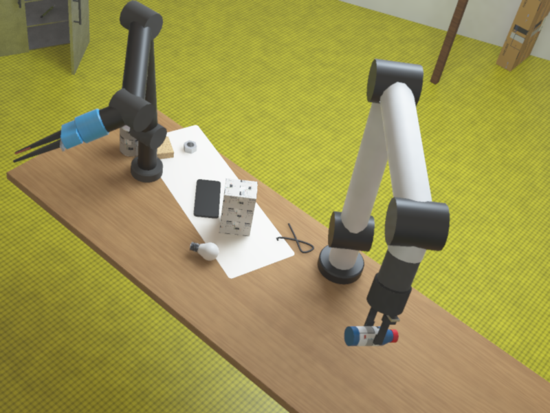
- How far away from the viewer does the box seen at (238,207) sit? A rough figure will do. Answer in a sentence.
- The camera is 2.2 m from the box seen at (238,207).
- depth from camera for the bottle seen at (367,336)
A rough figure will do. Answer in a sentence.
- It's about 1.7 m away.
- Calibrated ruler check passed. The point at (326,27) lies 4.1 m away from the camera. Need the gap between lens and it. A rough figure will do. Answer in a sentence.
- That's 4.1 m.
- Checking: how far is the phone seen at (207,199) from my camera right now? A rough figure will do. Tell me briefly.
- 2.1 m.
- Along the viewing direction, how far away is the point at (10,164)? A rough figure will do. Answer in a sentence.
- The camera is 3.1 m from the point at (10,164).
